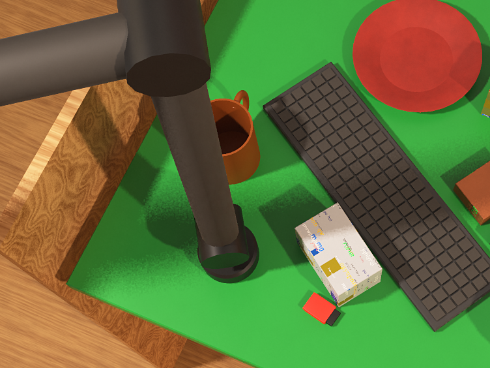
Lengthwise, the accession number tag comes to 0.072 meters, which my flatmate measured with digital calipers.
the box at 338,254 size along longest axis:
0.128 meters
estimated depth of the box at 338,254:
1.148 meters
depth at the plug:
1.187 meters
